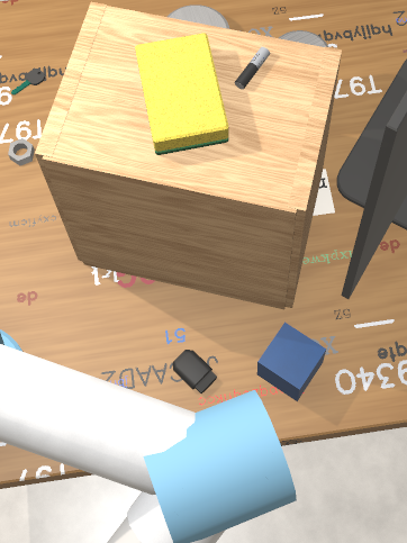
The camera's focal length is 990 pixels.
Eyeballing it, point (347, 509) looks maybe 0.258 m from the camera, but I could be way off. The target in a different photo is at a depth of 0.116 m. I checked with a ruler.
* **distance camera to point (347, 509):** 1.575 m.
